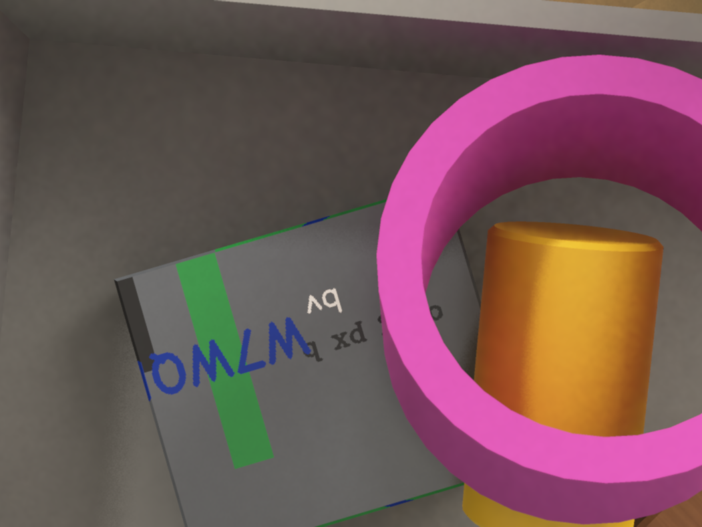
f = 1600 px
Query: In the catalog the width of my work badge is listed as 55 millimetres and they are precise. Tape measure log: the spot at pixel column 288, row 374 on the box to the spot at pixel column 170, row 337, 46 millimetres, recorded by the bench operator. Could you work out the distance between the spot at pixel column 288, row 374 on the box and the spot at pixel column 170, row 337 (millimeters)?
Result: 46 millimetres.
